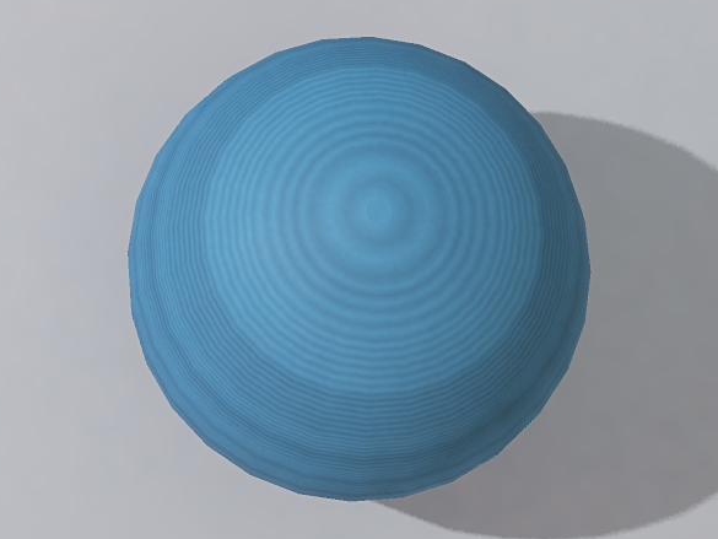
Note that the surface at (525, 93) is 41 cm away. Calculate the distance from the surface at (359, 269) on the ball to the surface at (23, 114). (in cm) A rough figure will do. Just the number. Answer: 9
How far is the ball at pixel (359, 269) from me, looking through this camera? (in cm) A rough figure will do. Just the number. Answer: 33
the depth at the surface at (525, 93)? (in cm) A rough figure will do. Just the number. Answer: 41
